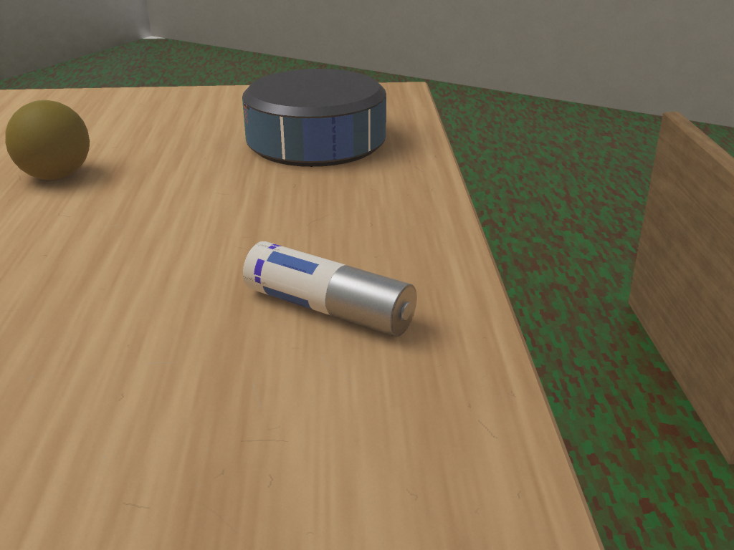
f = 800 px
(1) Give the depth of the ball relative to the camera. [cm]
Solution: 41.8 cm
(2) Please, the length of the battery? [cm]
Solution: 7.3 cm
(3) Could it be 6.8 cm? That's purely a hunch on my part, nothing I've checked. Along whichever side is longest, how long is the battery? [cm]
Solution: 7.3 cm
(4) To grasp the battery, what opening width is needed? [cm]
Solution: 2 cm
